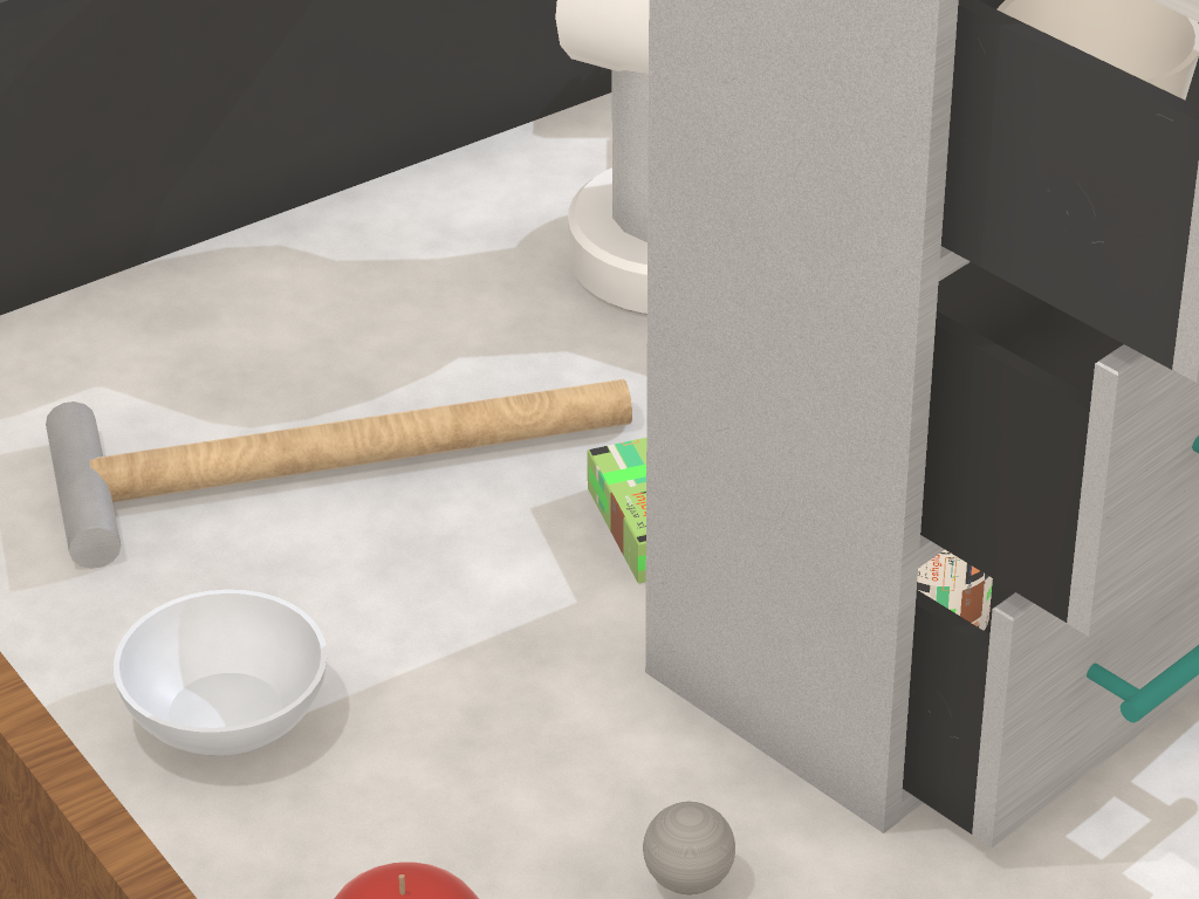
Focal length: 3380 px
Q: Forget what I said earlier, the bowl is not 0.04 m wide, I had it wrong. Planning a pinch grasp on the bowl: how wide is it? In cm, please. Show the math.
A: Depth ~ 163.7 cm
Endpoints: (114, 673), (324, 673)
Apparent size = 324 - 114 = 210 px
Real size = depth * apparent size / focal length = 163.7 * 210 / 3380 = 10.2 cm
